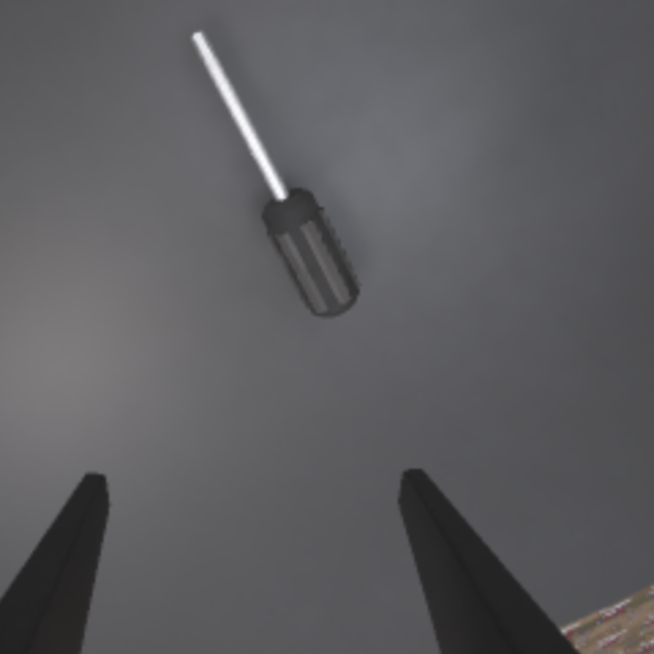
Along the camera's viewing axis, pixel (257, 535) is 12 in out.
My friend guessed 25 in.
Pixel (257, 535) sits 12 in from the camera.
